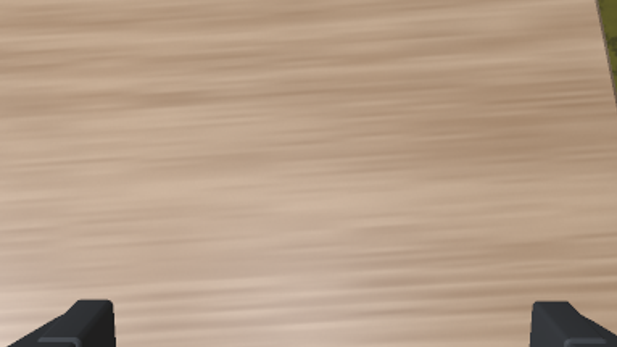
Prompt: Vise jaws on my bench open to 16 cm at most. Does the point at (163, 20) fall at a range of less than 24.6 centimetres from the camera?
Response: Yes

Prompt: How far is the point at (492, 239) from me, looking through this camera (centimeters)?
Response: 18.2

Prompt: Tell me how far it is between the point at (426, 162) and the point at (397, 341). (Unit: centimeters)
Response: 5.5

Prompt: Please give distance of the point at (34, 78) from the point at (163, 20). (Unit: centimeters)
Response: 4.7

